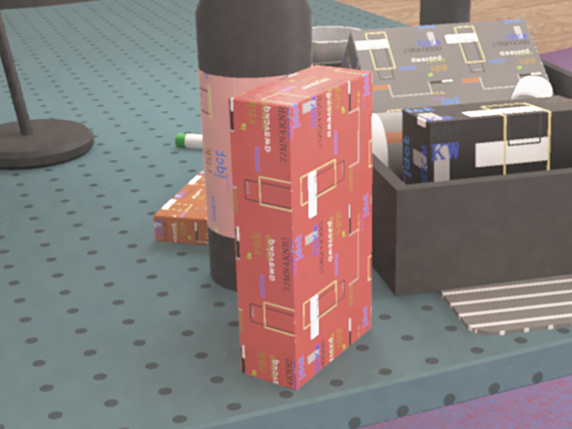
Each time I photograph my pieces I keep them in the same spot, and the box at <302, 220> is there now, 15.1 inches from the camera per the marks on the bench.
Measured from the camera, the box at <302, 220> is 15.1 inches away.
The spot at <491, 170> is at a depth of 20.7 inches.
